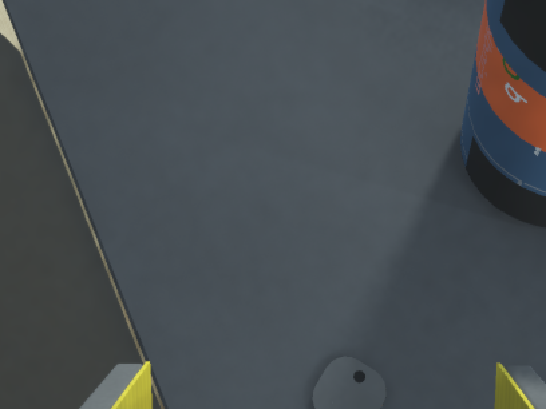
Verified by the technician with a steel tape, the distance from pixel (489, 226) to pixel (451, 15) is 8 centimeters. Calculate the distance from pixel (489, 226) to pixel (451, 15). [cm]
Using the given value, 8 cm.
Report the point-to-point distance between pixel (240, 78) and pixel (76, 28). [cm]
7.4 cm
